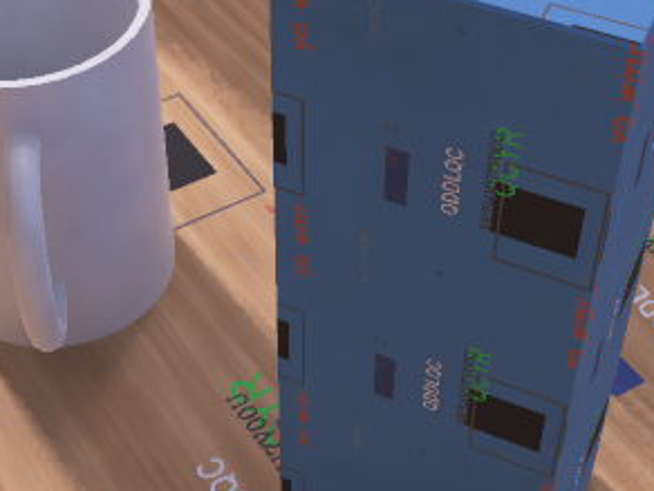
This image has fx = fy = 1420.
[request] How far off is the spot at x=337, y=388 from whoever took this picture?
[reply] 13.5 inches
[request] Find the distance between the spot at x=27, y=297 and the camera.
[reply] 15.6 inches
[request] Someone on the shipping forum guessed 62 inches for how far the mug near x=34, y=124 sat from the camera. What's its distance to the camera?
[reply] 15.7 inches
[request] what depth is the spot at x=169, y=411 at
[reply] 17.6 inches
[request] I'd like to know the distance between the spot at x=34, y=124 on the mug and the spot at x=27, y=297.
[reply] 1.9 inches
